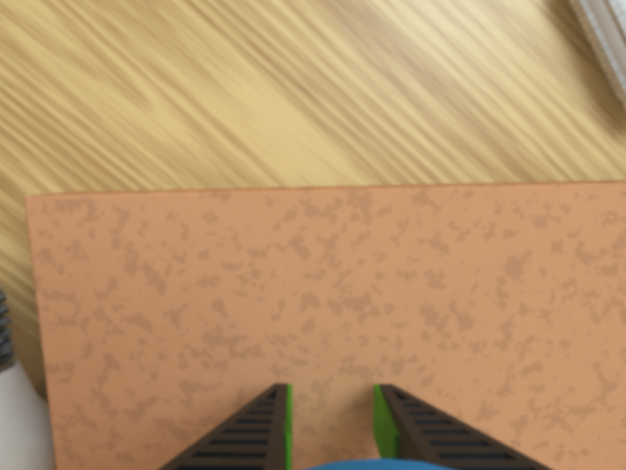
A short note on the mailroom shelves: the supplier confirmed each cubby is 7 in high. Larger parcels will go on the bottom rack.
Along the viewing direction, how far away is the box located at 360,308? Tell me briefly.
Approximately 5.8 in.

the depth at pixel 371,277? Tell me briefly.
It's roughly 5.8 in from the lens.

